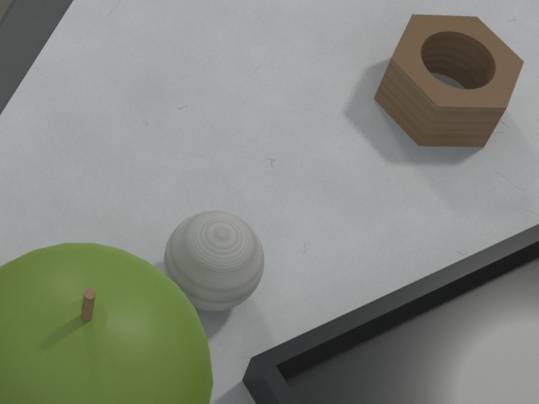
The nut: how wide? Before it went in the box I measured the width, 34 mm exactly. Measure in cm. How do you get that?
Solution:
Real size = 3.4 cm (as stated)
Answer: 3.4 cm
